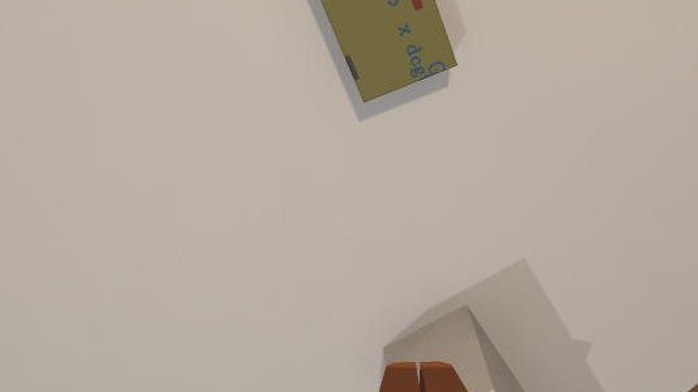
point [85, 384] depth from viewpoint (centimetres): 49.8
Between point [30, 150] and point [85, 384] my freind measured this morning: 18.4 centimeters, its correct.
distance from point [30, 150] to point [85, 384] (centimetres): 18.4
